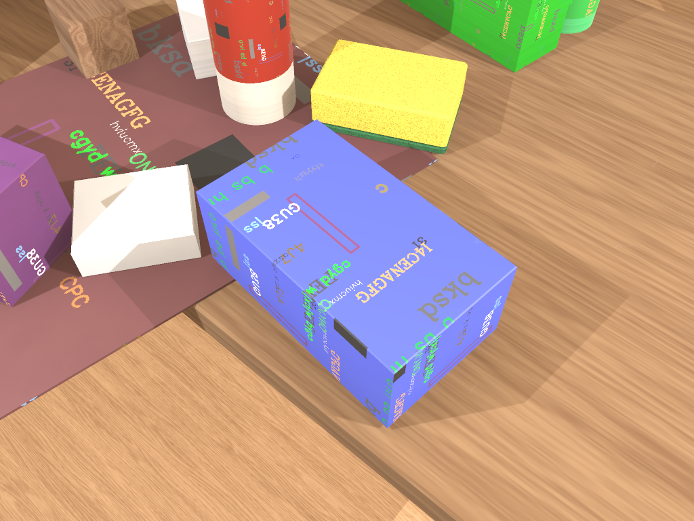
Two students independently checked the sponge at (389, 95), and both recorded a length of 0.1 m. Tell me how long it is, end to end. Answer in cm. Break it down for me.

Physical size: about 10.0 cm (as stated)
So the length is 10.0 cm.
